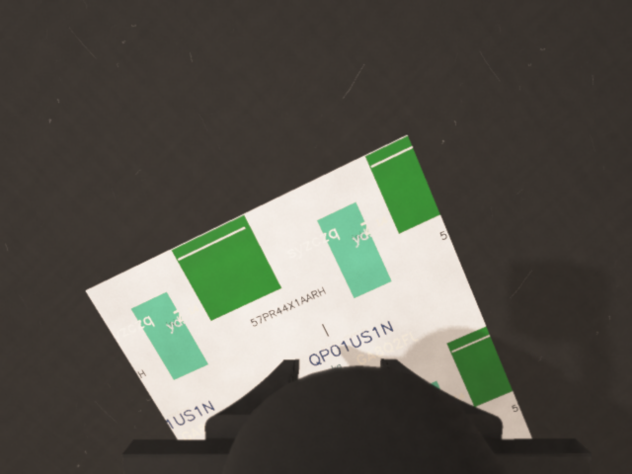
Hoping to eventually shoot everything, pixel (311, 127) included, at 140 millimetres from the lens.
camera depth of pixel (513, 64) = 156 millimetres
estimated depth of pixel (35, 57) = 154 millimetres
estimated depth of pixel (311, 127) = 160 millimetres
